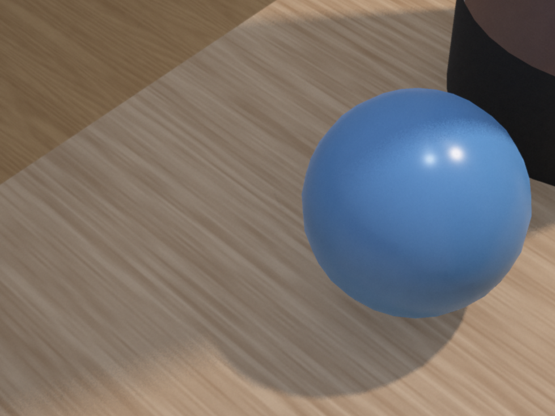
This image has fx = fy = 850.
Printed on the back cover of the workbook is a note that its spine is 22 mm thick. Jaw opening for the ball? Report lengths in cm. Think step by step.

Depth ≈ 19.8 cm
Endpoints: (328, 130), (505, 275)
Apparent size = √((505 − 328)² + (275 − 130)²) = 229 px
Physical size = depth × apparent size ÷ focal length = 19.8 × 229 ÷ 850 = 5.3 cm
